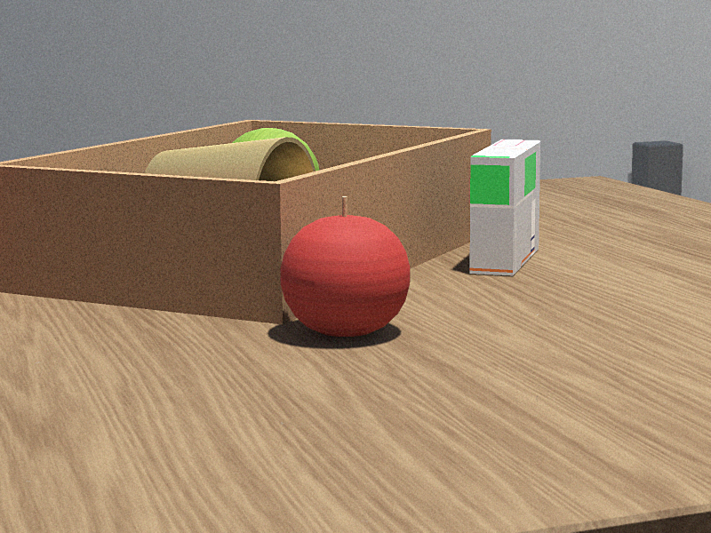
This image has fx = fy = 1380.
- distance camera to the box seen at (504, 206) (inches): 33
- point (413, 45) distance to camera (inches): 164
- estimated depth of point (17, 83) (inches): 200
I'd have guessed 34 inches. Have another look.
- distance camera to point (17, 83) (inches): 200
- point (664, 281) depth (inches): 33
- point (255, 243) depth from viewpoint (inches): 29
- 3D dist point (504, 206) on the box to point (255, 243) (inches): 7
